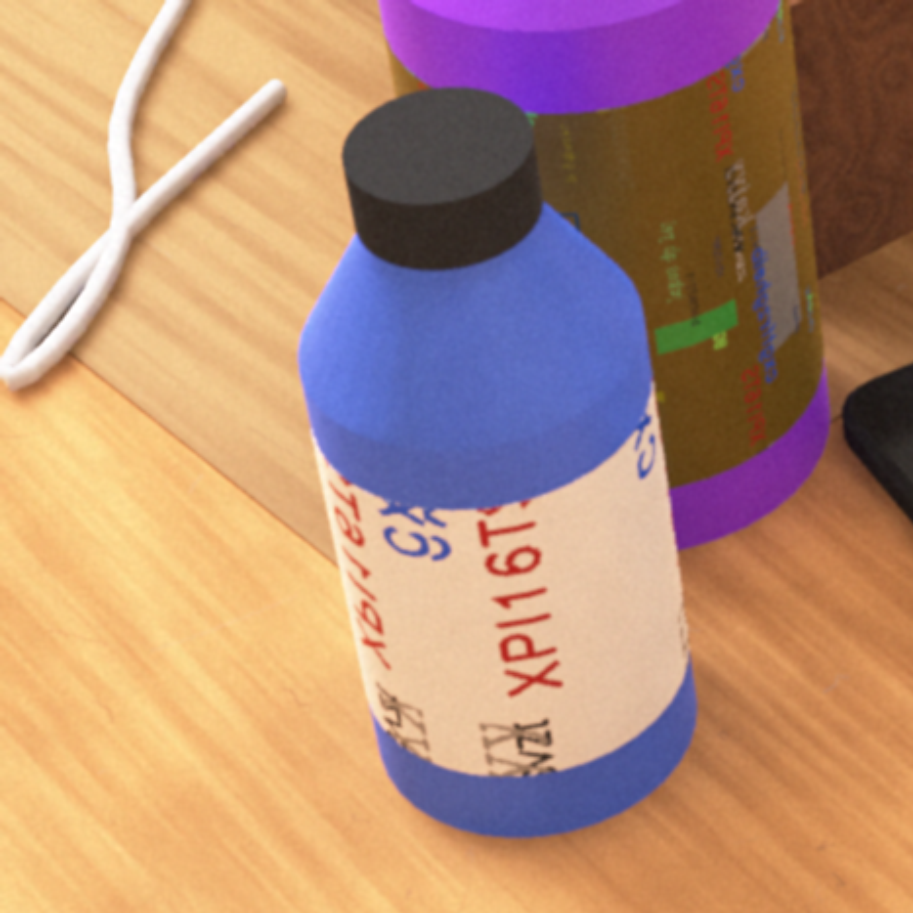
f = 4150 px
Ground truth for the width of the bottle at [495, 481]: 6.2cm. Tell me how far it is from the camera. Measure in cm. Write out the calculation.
Real size = 6.2 cm (from the question)
Opposite edges: (326, 495), (659, 428)
Apparent size = sqrt((659 - 326)^2 + (495 - 428)^2) = 340 px
Distance = focal length * real size / apparent size = 4150 * 6.2 / 340 = 75.7 cm
